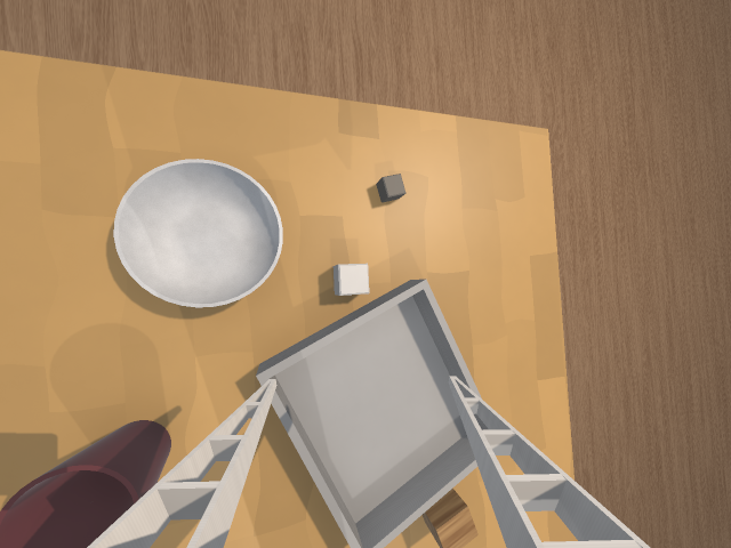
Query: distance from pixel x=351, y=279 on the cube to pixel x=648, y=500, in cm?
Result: About 268.5 centimeters
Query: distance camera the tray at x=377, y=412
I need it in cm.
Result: About 29.5 centimeters
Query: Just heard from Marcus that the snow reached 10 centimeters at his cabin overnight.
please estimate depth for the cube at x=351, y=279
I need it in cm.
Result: About 26.4 centimeters
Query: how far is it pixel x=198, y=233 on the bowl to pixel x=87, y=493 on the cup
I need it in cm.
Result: About 21.4 centimeters
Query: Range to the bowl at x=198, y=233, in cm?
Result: About 25.1 centimeters
